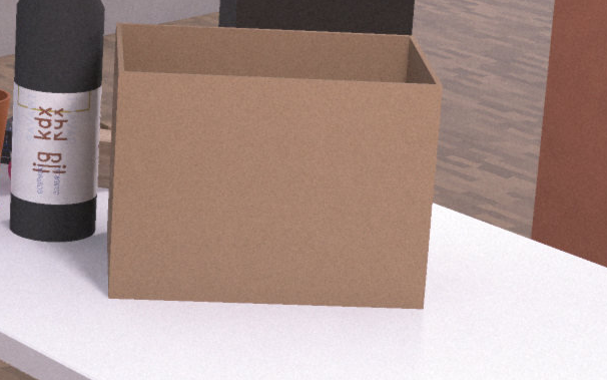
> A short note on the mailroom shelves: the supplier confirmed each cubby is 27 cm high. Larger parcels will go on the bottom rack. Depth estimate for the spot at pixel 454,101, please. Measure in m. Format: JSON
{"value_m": 6.26}
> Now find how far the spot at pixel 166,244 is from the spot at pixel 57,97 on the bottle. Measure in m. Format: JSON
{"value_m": 0.22}
